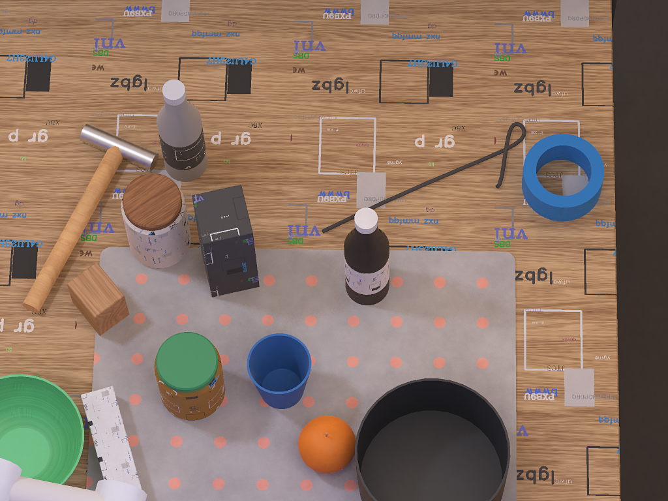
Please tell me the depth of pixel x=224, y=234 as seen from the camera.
3.44 m
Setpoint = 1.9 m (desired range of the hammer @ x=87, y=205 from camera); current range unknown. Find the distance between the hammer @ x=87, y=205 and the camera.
3.64 m
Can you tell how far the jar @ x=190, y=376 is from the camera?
3.44 m
